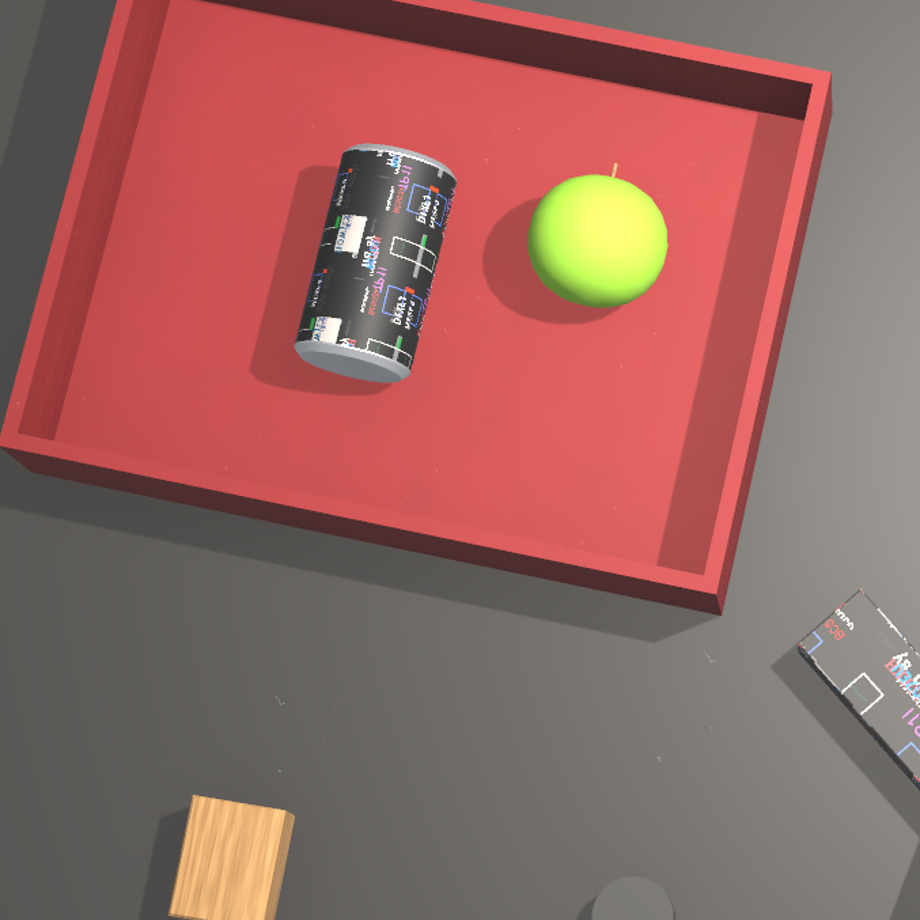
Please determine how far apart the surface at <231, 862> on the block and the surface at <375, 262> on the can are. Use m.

Estimated: 0.34 meters.

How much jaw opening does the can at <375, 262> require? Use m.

Around 0.06 meters, I'd say.

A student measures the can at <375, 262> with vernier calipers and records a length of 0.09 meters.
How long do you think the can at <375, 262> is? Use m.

0.09 meters end to end.

